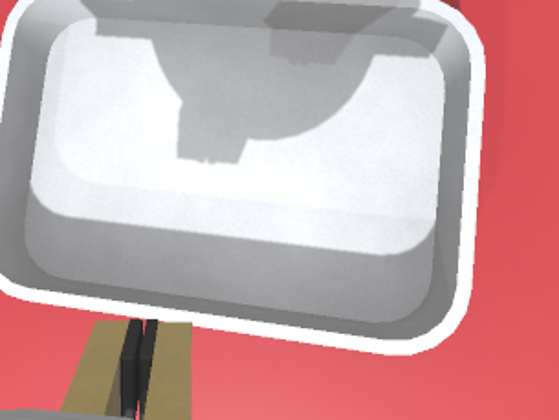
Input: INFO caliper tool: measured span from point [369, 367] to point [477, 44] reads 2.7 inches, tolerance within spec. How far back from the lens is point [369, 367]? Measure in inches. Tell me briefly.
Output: The depth at point [369, 367] is 5.4 inches.
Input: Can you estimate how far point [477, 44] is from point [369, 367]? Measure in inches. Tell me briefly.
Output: Between point [369, 367] and point [477, 44], the distance is 2.7 inches.
